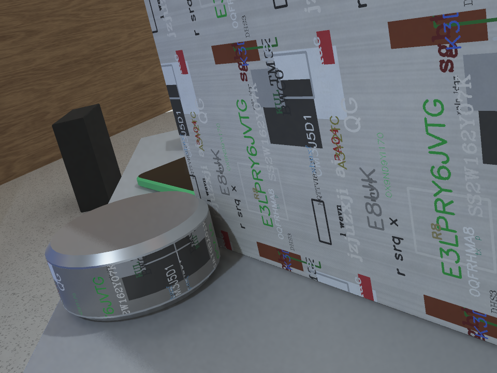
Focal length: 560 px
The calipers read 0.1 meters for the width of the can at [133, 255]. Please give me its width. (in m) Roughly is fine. 0.1 meters
